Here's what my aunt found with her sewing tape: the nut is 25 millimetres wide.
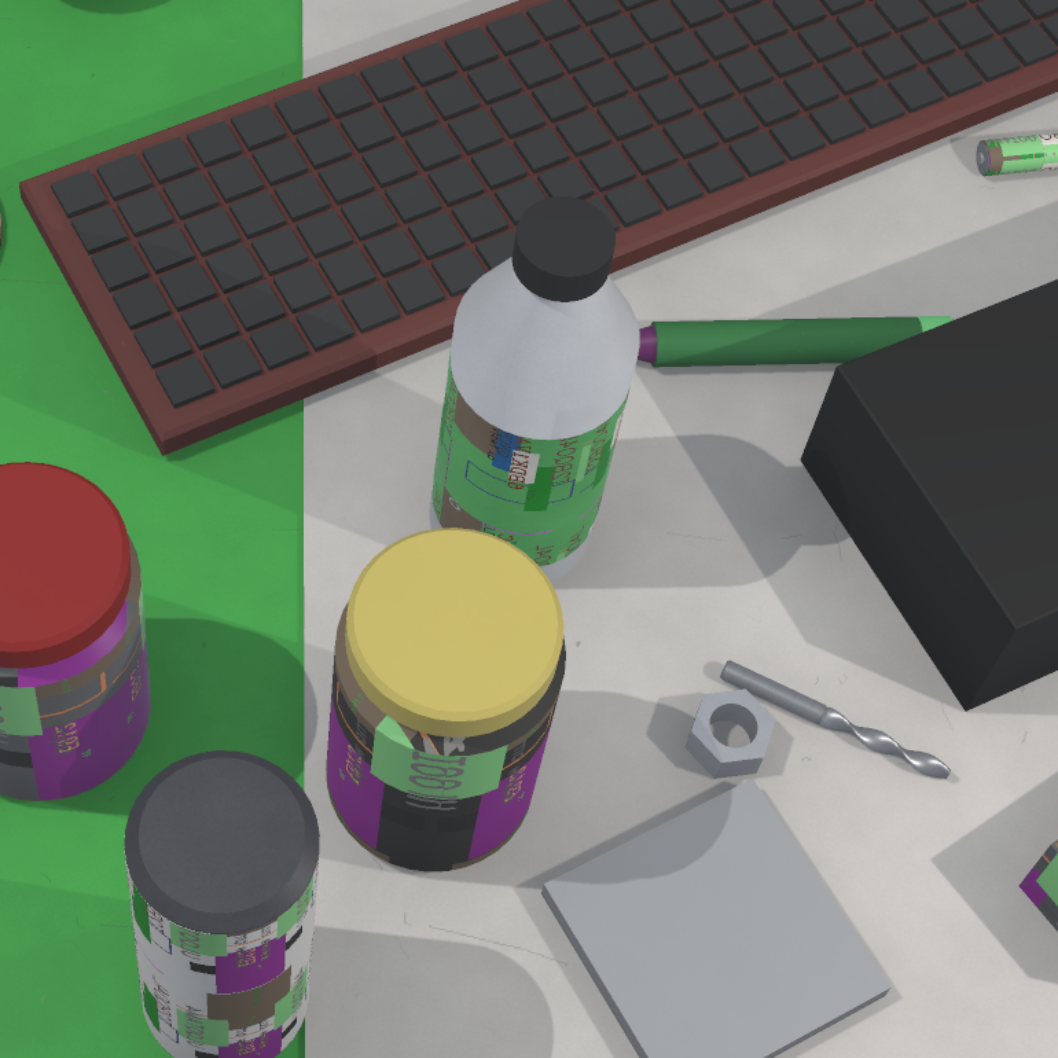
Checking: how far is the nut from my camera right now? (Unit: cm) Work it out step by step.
Real span ~ 2.5 cm (your figure)
Edge pixels: (695, 722), (765, 745)
Span in pixels = sqrt((765 - 695)**2 + (745 - 722)**2) = 74 px
Focal length ~ 2330 px
Depth = focal length * real span / span in pixels = 2330 * 2.5 / 74 = 78.7 cm
